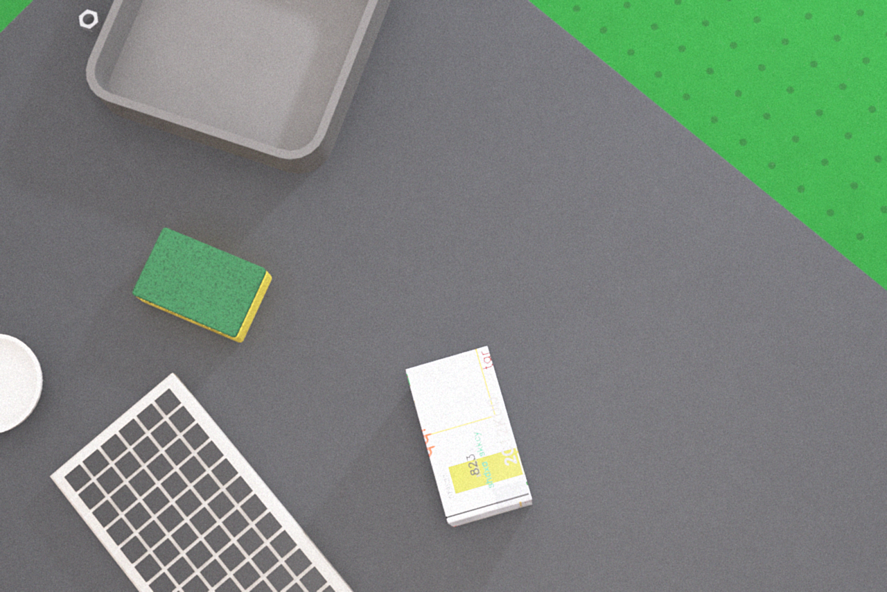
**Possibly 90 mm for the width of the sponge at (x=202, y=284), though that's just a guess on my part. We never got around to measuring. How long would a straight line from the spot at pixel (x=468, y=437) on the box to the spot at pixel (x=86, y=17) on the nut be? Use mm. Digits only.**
520

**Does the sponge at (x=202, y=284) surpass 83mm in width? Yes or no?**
no

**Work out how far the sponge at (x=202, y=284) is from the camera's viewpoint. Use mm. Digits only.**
1086

